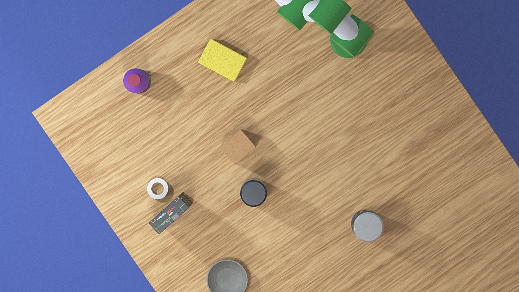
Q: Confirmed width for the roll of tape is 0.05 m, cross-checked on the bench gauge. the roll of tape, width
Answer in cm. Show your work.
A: Physical span ≈ 5.0 cm (from the question)
No estimate is needed, so the answer is 5.0 cm.
